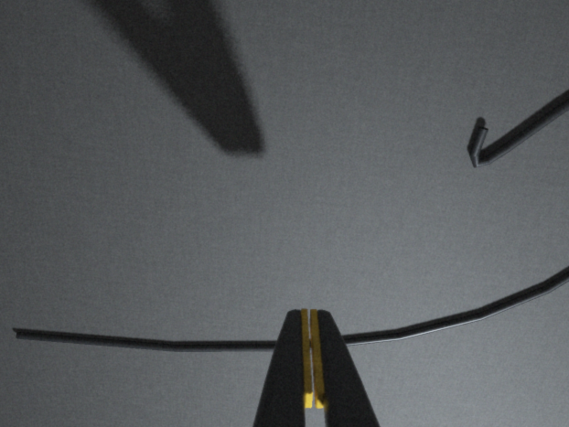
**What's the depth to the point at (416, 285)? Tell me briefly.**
Roughly 21.1 cm.

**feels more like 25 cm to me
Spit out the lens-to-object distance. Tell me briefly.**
I'd estimate 21.1 cm.

